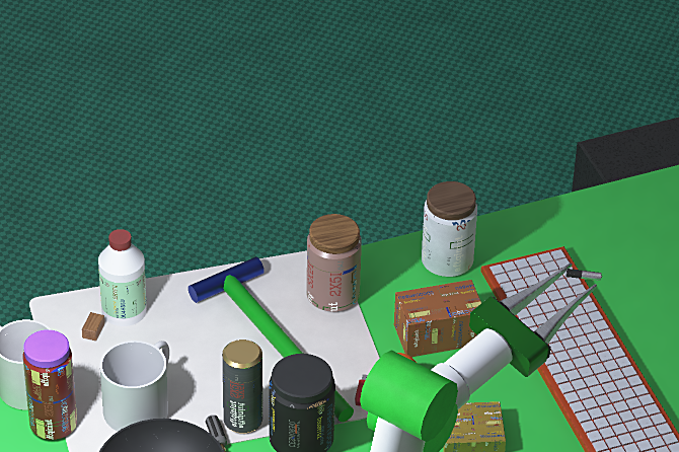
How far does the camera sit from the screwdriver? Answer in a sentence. The screwdriver has a depth from the camera of 3.48 m.
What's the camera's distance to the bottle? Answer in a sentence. The range from the camera to the bottle is 3.57 m.
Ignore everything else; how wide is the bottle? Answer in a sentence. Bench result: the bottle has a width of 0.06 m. Measured across, the bottle comes to 0.06 m.
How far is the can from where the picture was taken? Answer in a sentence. The can has a depth from the camera of 3.3 m.
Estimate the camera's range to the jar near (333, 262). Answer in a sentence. The jar near (333, 262) sits 3.46 m from the camera.
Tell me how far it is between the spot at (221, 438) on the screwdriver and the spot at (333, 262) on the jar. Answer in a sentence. Measured in 3D, the distance from the spot at (221, 438) on the screwdriver to the spot at (333, 262) on the jar is 0.29 m.
